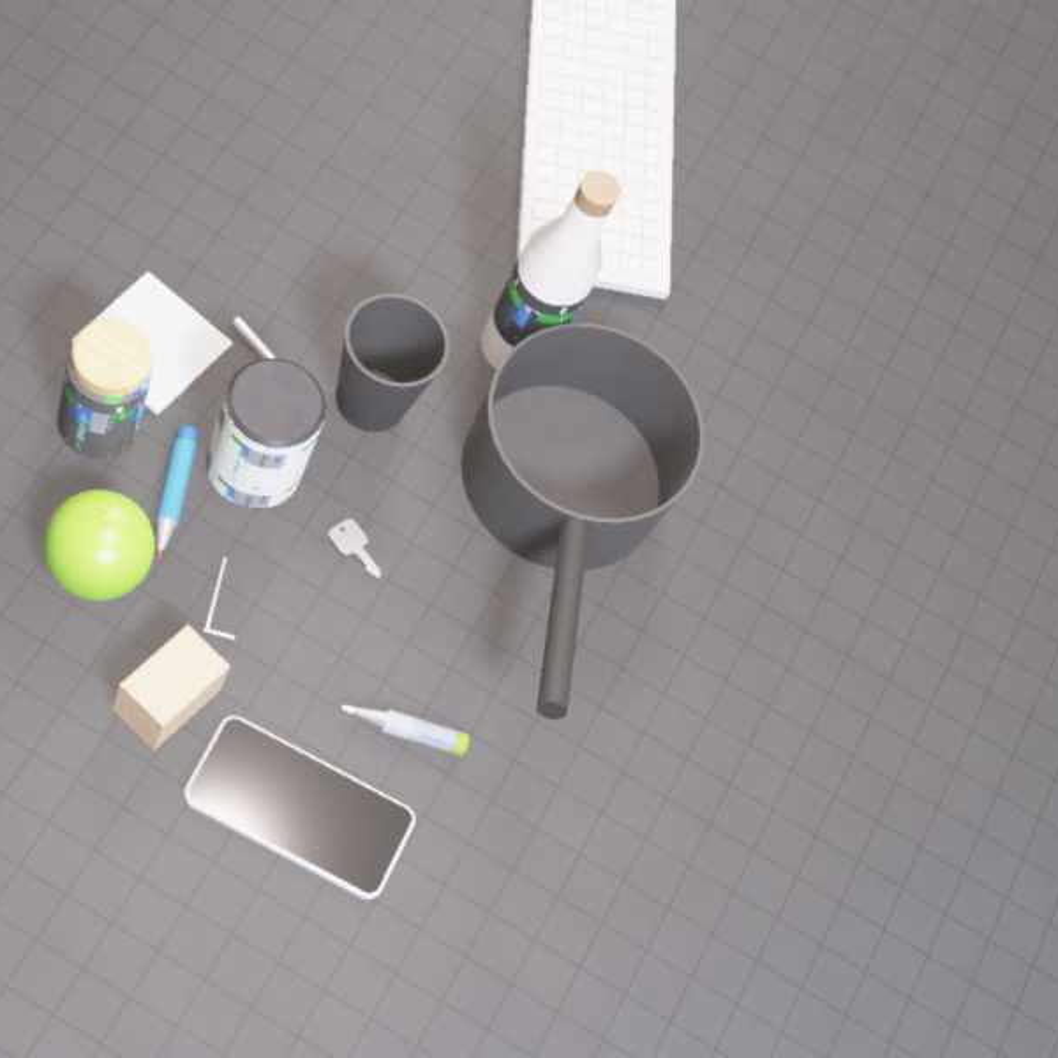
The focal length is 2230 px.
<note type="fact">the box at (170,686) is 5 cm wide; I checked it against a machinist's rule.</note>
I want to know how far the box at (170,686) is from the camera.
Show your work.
Real size = 5.0 cm (as stated)
Opposite edges: (147, 662), (194, 712)
Apparent size = sqrt((194 - 147)**2 + (712 - 662)**2) = 69 px
Distance = focal length * real size / apparent size = 2230 * 5.0 / 69 = 161.6 cm
